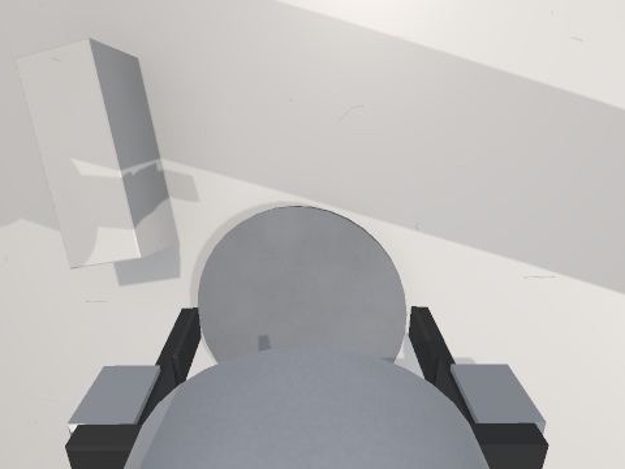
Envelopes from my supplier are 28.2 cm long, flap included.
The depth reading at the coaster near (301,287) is 20.1 cm.
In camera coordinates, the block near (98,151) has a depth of 17 cm.
